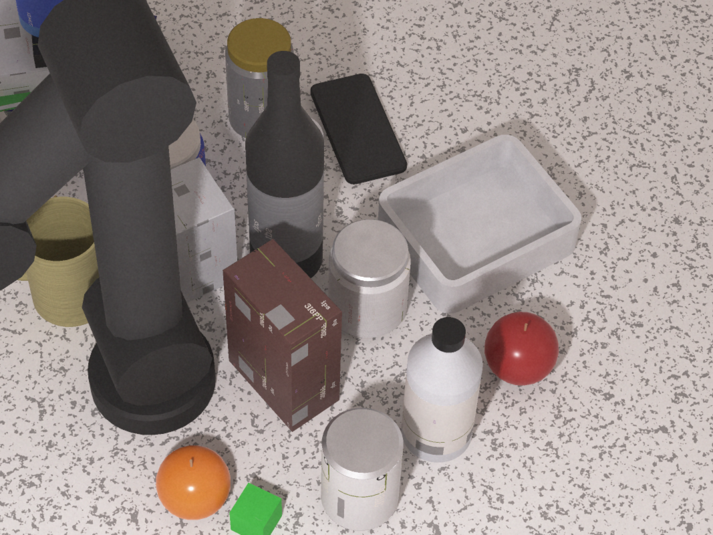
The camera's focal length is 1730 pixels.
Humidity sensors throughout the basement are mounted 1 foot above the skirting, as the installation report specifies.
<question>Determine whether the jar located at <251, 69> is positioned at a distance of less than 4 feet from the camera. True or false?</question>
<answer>False</answer>
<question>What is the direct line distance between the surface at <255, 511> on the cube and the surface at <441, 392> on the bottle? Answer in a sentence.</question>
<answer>Measured in 3D, the distance from the surface at <255, 511> on the cube to the surface at <441, 392> on the bottle is 0.7 feet.</answer>
